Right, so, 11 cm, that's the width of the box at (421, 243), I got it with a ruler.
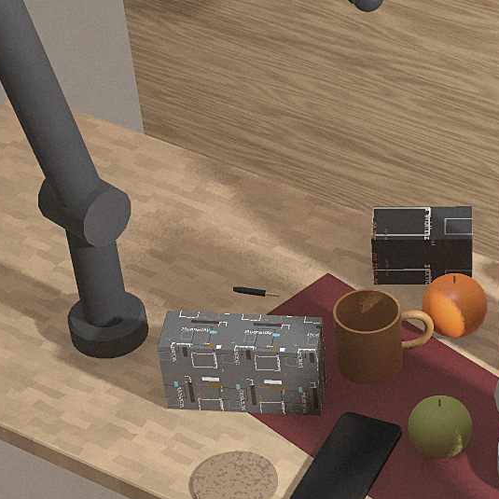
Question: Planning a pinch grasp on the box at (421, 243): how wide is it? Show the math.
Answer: Actual size = 11.0 cm, as given
Answer: 11.0 cm
